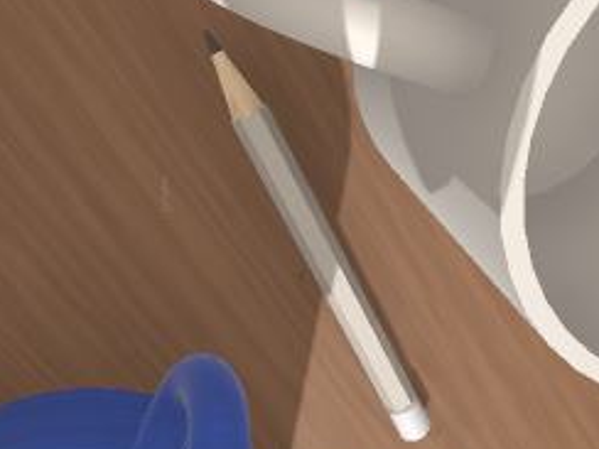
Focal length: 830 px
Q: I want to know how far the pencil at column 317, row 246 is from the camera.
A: 18.4cm
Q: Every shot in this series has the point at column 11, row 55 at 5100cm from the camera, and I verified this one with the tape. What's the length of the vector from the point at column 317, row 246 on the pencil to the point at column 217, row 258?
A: 2.3cm
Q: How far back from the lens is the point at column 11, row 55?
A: 5100cm can't be right. It looks like about 17cm.
